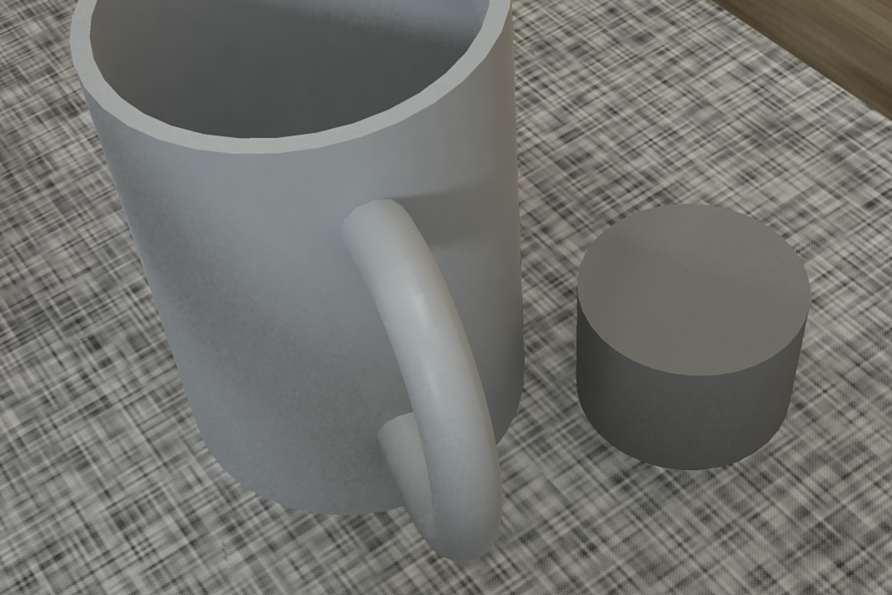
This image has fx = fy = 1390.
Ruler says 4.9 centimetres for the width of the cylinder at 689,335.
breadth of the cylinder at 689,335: 4.9 centimetres
